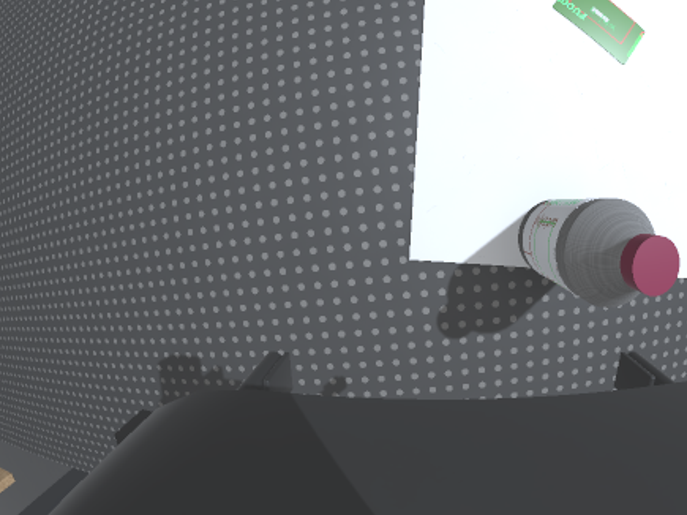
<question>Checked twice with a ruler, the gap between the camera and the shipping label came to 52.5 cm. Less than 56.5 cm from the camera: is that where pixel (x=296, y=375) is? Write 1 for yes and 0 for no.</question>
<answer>1</answer>
